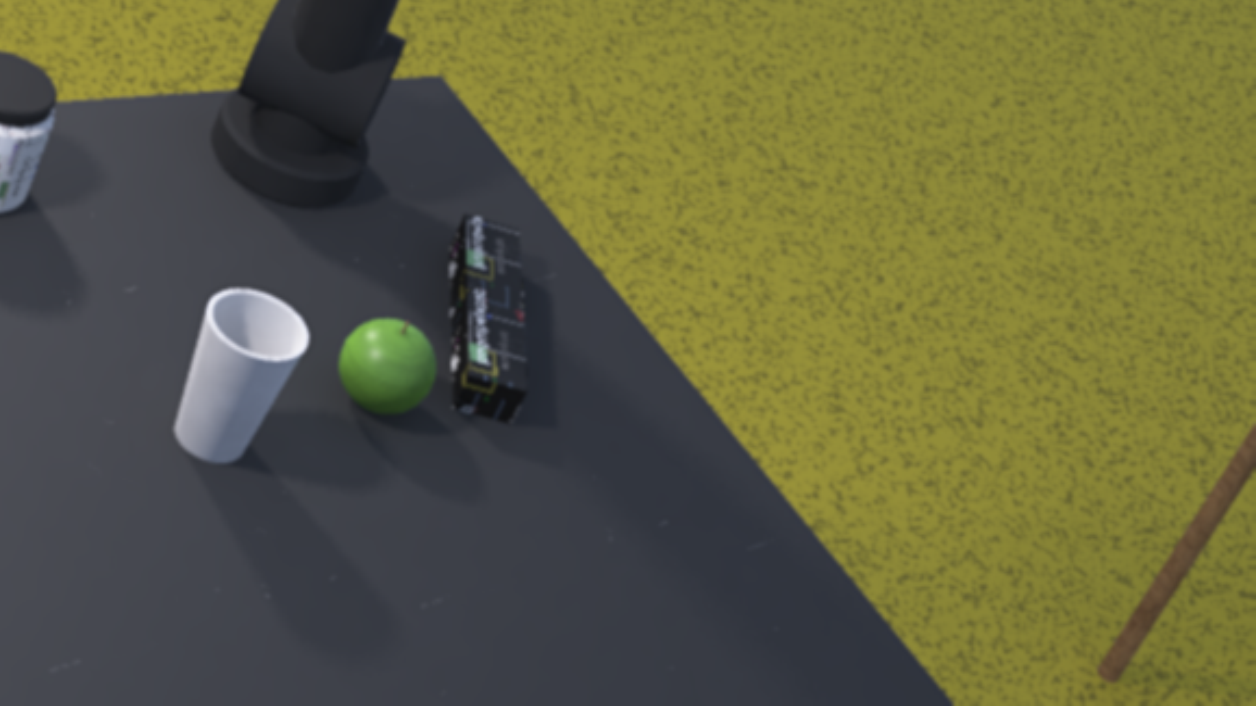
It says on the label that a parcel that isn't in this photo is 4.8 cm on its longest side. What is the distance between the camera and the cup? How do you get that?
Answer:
Physical size ≈ 12.2 cm
Opposite edges: (212, 461), (267, 296)
Size in the image = sqrt((267 - 212)^2 + (461 - 296)^2) = 174 px
Focal length ≈ 3640 px
Depth = focal length * physical size / size in the image = 3640 * 12.2 / 174 = 255.2 cm
